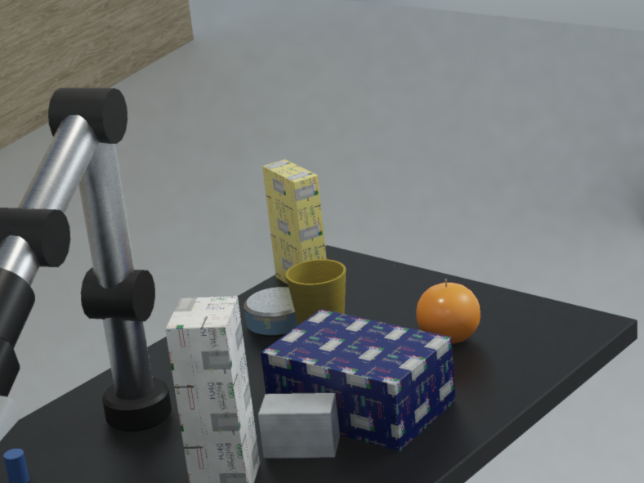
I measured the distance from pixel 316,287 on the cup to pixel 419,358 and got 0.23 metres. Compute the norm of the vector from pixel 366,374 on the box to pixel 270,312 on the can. Straight line: 0.31 metres.
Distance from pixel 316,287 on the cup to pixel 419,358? 0.23 metres
